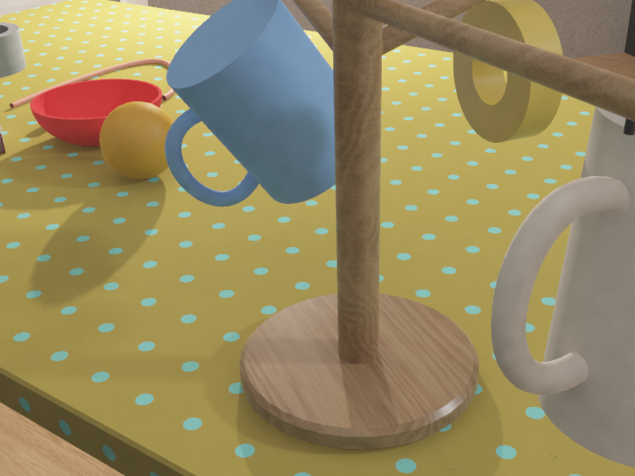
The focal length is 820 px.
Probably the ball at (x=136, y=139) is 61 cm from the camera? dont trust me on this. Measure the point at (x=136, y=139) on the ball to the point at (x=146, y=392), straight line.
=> 28.4 cm
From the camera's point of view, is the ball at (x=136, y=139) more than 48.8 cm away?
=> yep
